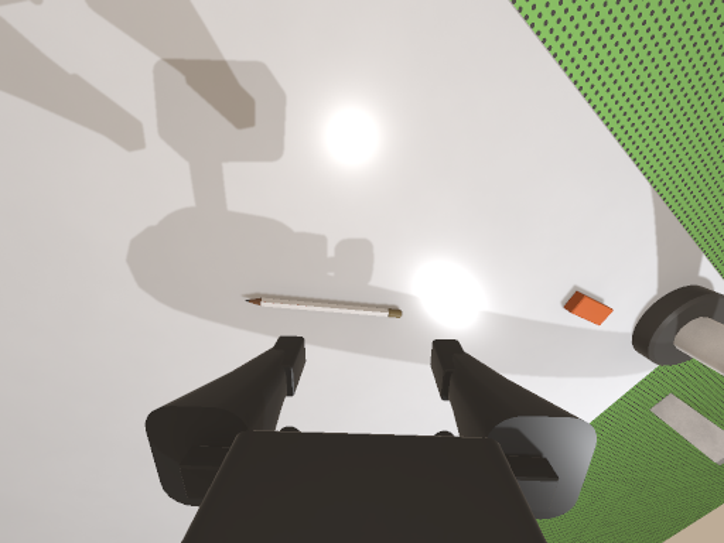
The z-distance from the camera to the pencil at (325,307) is 22.4 cm.
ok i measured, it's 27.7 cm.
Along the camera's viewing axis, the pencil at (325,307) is 27.7 cm out.
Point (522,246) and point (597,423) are 261.2 cm apart.
